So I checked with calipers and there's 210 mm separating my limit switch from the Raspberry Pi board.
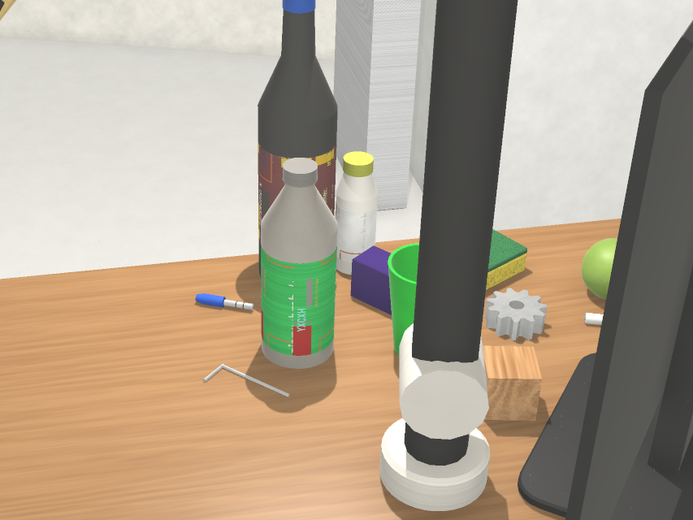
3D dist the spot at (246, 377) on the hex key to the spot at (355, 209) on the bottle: 215 mm
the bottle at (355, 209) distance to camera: 1170 mm
